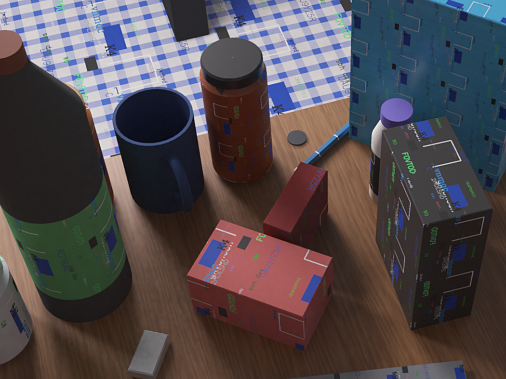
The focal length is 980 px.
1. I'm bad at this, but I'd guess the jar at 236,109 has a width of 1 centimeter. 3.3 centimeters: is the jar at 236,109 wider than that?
yes
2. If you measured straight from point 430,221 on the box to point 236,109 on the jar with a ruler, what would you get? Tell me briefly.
About 24.4 centimeters.
